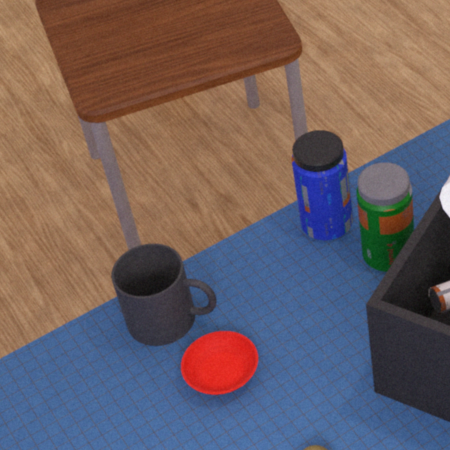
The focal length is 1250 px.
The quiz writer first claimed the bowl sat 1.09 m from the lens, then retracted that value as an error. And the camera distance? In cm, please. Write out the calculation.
Actual span ~ 9.2 cm
Edges: (181, 362), (256, 362)
Span in the image = 256 - 181 = 75 px
Depth = focal length * actual span / span in the image = 1250 * 9.2 / 75 = 153.3 cm
